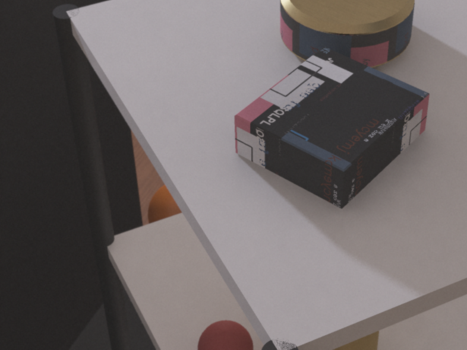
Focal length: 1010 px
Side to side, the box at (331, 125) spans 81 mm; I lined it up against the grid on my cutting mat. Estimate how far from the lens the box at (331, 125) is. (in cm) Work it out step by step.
Real span = 8.1 cm (from the question)
Edges: (269, 89), (396, 157)
Apparent span = sqrt((396 - 269)^2 + (157 - 89)^2) = 144 px
Depth = focal length * real span / apparent span = 1010 * 8.1 / 144 = 56.8 cm
